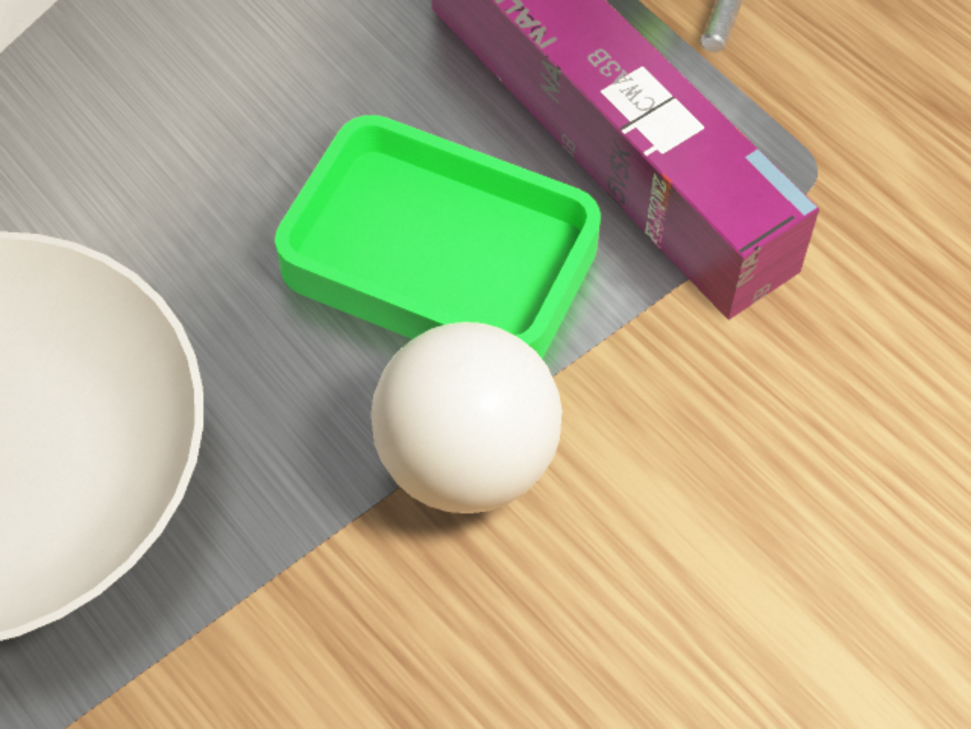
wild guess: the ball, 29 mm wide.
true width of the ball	64 mm
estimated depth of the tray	663 mm
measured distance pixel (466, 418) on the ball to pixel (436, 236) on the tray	129 mm
